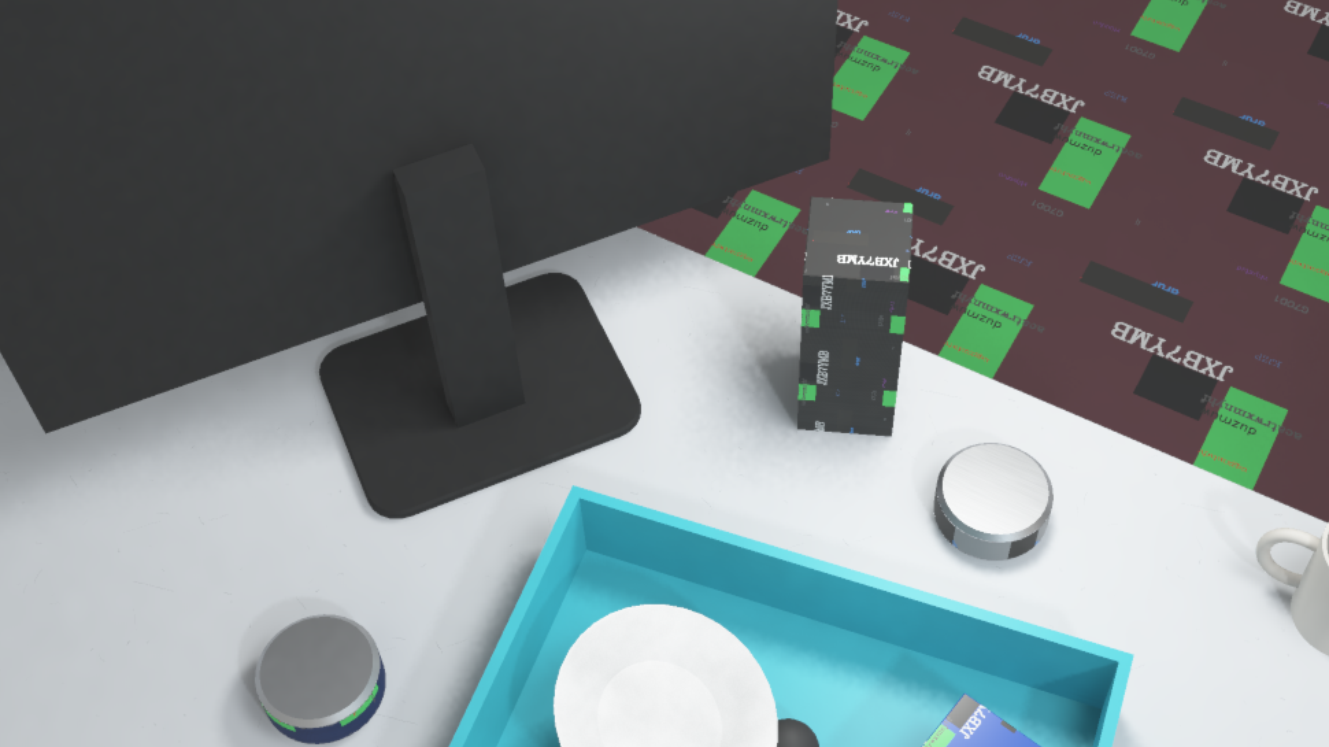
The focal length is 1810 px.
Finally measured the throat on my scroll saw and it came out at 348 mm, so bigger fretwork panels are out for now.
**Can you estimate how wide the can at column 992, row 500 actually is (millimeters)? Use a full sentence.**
Measured across, the can at column 992, row 500 comes to 82 mm.

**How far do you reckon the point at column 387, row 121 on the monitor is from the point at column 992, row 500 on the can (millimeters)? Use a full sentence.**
A string stretched from the point at column 387, row 121 on the monitor to the point at column 992, row 500 on the can would measure 509 mm.

